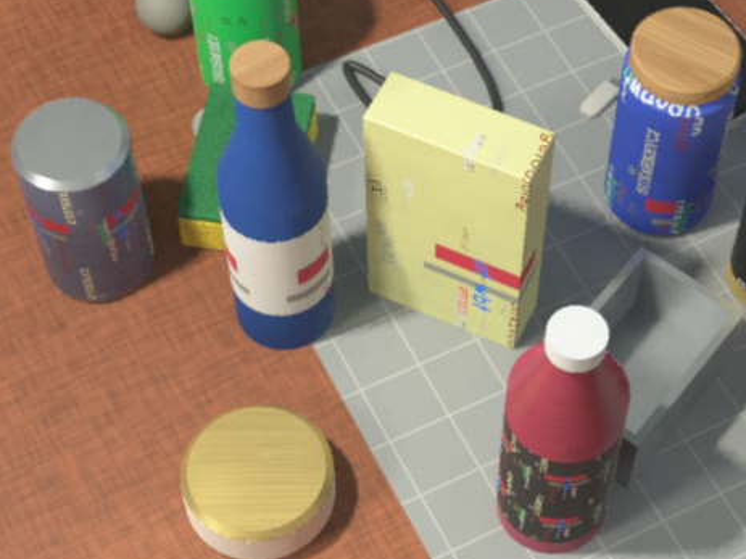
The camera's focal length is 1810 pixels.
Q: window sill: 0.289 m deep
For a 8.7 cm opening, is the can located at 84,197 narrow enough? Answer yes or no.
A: Yes.
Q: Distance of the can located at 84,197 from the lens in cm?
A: ~100.3 cm.
